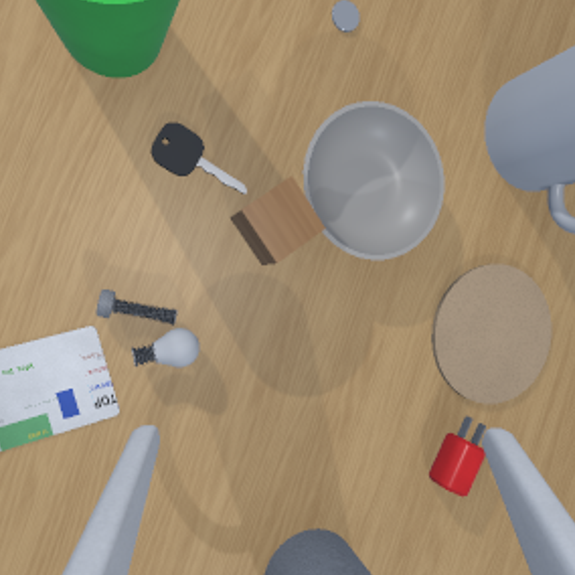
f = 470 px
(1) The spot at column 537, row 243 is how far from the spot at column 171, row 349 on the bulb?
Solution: I'd say 0.279 meters.
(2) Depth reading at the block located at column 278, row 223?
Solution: Depth: 0.261 meters.
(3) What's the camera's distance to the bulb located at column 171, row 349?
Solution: Around 0.258 meters.
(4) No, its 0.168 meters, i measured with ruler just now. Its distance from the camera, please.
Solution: The stated value is 0.168 meters.
